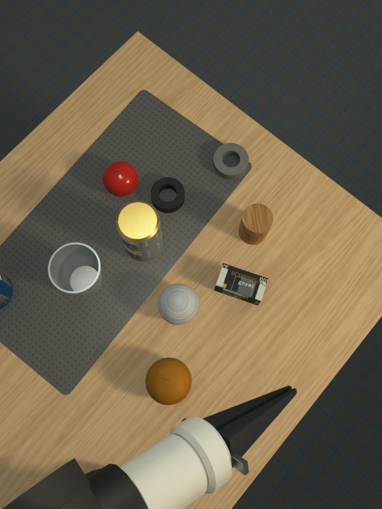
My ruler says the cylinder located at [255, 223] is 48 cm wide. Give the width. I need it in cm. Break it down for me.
48 cm can't be right, so I'll go by the picture.
Distance ~ 86.8 cm
Opposite edges: (241, 219), (269, 229)
Span in pixels = sqrt((269 - 241)**2 + (229 - 219)**2) = 30 px
Focal length ~ 540 px
True span = distance * span in pixels / focal length = 86.8 * 30 / 540 = 4.8 cm
